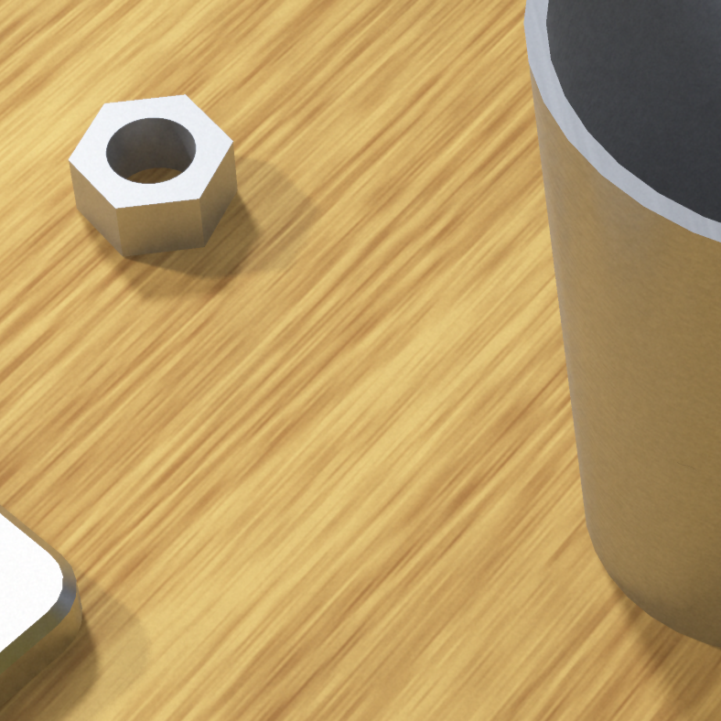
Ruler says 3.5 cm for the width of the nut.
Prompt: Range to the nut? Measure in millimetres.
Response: The depth is 577 mm.

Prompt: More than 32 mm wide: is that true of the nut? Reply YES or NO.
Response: YES

